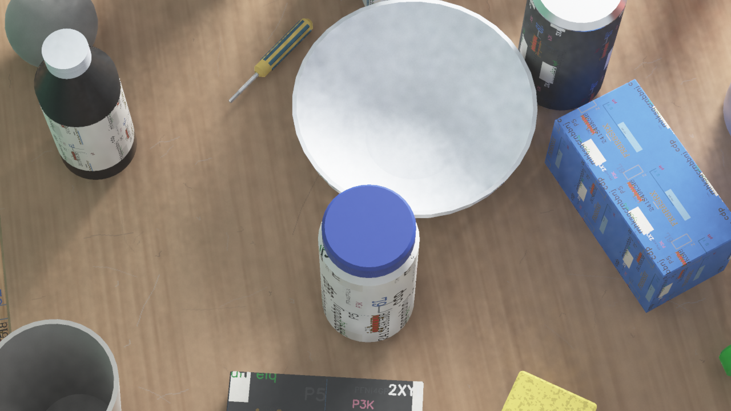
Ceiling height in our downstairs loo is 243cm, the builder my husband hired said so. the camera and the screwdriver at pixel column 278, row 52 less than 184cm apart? Yes.
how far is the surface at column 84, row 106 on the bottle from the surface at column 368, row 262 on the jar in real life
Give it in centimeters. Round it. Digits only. 23
